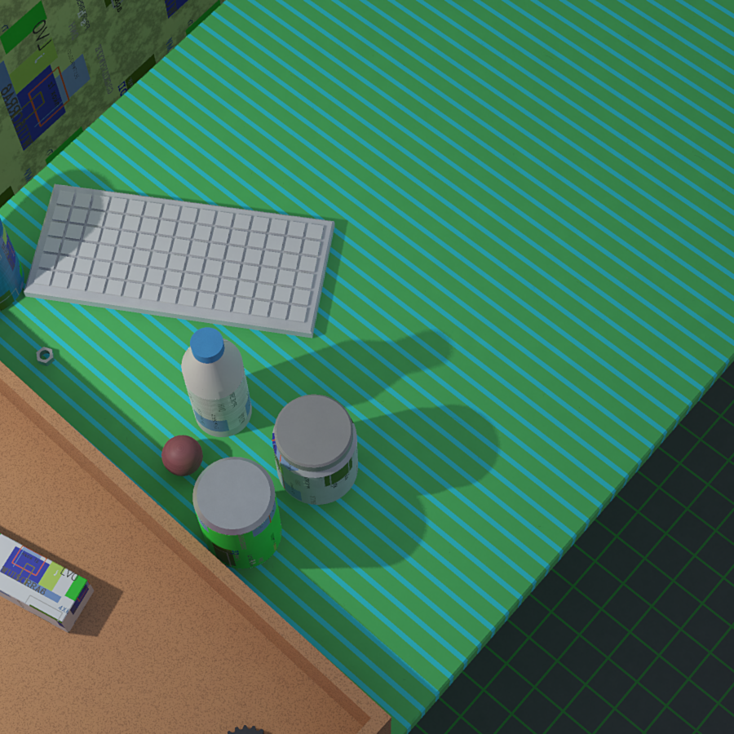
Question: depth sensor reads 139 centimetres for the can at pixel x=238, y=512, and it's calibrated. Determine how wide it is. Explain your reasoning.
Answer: Depth = 139.0 cm, as given
Opposite edges: (200, 525), (276, 500)
Size in pixels = √((276 - 200)² + (525 - 500)²) = 80 px
Focal length ≈ 1560 px
Physical size = depth · size in pixels / focal length = 139.0 · 80 / 1560 = 7.1 cm
